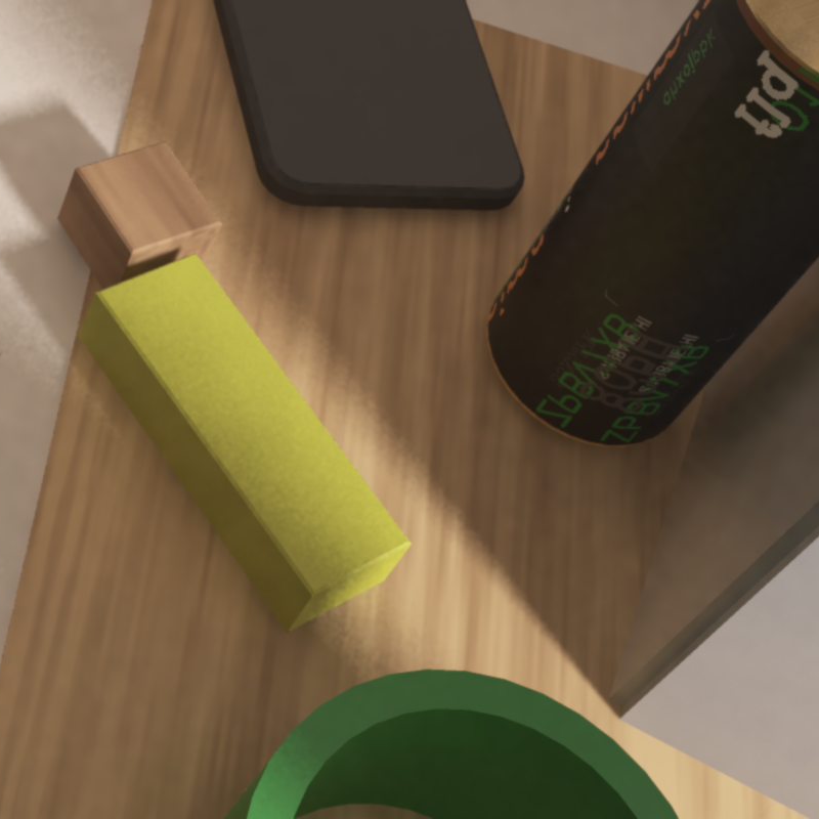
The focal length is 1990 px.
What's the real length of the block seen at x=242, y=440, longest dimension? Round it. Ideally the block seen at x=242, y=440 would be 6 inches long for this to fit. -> 3 inches.
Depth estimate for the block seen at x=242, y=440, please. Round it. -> 17 inches.
